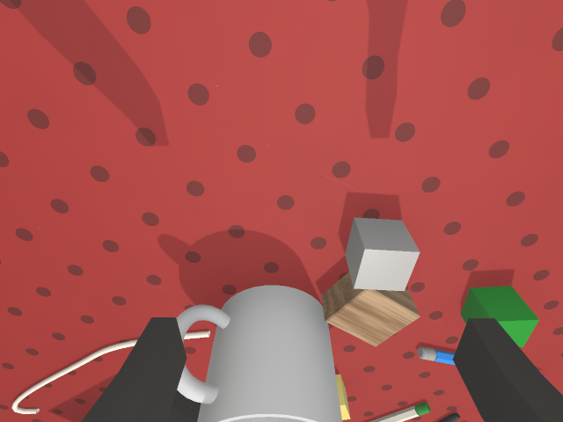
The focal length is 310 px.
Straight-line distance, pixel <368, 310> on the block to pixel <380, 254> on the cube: 5.4 cm.
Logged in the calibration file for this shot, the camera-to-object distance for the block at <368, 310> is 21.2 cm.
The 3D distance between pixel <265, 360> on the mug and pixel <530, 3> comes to 22.1 cm.
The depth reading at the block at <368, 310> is 21.2 cm.
